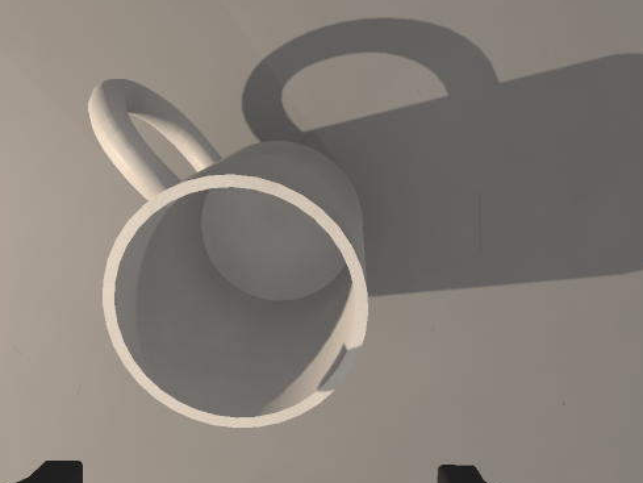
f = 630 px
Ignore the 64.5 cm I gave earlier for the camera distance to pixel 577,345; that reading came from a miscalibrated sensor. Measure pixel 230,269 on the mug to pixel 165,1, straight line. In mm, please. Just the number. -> 103
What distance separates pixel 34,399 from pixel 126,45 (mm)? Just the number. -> 155
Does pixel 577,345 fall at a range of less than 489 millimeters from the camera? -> Yes
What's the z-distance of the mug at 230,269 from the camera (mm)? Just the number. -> 250
